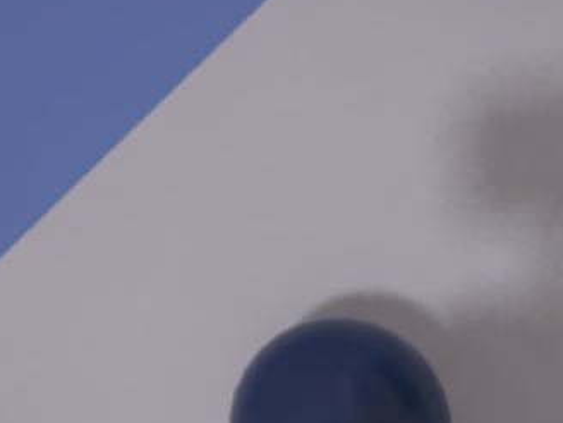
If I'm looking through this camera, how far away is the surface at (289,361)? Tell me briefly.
Maybe 15 centimetres.
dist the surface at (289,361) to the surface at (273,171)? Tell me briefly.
Straight line: 9.1 centimetres.
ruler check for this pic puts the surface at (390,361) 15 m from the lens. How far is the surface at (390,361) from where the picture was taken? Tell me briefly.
I think there's been a mix-up: it looks like 14.9 centimetres, not 15 m.
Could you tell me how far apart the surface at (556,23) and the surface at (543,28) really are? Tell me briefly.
Close to 0.5 centimetres.
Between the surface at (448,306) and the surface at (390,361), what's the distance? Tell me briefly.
About 6.3 centimetres apart.
